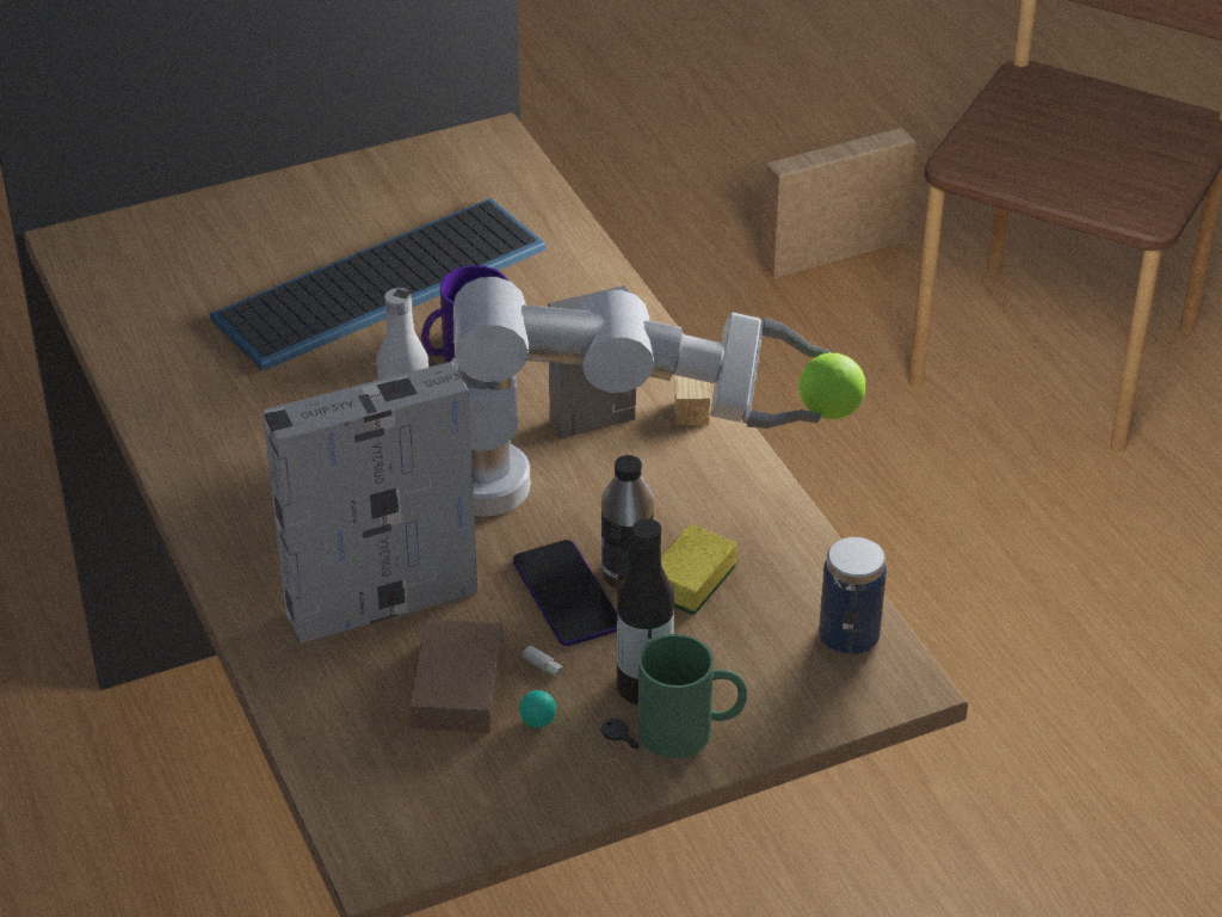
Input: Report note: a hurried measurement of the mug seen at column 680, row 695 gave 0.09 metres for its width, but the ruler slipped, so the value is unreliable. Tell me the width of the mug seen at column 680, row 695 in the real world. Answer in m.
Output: 0.11 metres
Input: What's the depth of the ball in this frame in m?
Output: 2.65 metres
